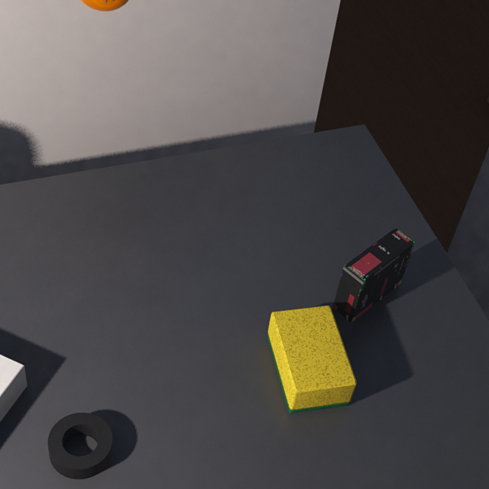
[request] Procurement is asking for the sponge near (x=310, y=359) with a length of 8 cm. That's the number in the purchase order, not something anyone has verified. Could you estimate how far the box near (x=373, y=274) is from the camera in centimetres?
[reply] About 91.8 cm from the camera.
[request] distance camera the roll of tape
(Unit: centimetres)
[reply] Approximately 80.6 cm.
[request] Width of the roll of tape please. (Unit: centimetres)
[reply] About 5.7 cm across.
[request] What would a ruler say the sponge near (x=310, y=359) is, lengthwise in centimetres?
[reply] 10.1 cm, roughly.
